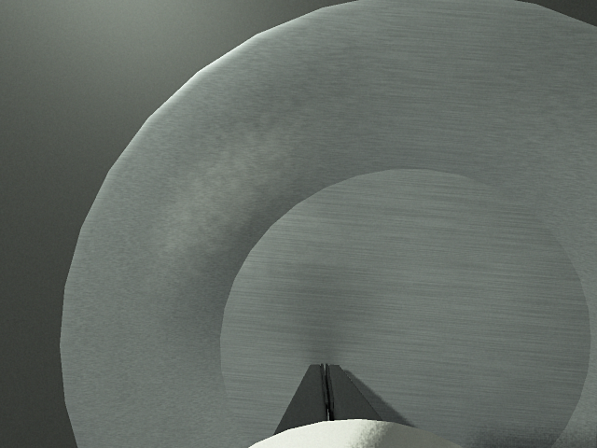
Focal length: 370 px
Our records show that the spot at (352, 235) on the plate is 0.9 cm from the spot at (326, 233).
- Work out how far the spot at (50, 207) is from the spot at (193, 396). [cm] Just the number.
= 8.5
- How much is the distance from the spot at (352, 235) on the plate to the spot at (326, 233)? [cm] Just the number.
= 0.9
